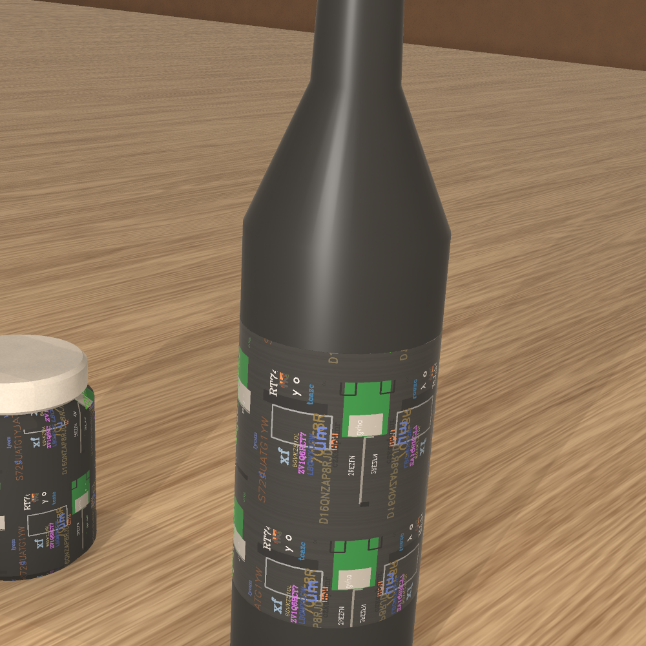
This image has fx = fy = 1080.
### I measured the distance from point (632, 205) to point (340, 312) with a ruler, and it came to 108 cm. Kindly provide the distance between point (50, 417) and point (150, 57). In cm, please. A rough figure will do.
roughly 251 cm

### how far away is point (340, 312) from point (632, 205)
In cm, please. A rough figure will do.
108 cm

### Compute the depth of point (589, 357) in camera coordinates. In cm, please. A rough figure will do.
roughly 82 cm

